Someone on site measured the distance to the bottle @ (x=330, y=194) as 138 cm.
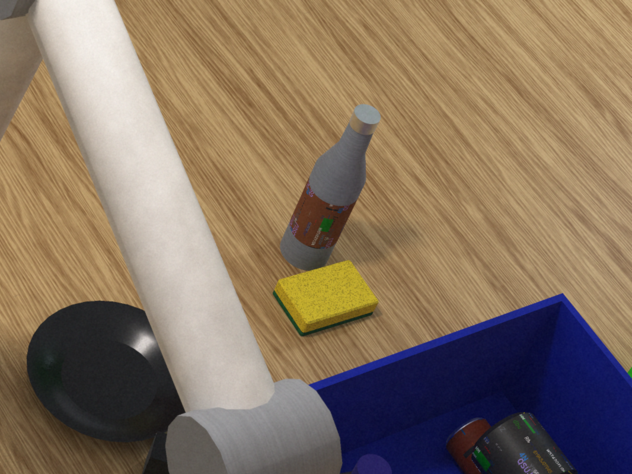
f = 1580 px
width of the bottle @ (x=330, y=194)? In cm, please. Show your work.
Depth = 138.0 cm (from the question)
Edges: (310, 175), (357, 198)
Size in pixels = sqrt((357 - 310)^2 + (198 - 175)^2) = 52 px
Real size = depth * size in pixels / focal length = 138.0 * 52 / 1580 = 4.5 cm
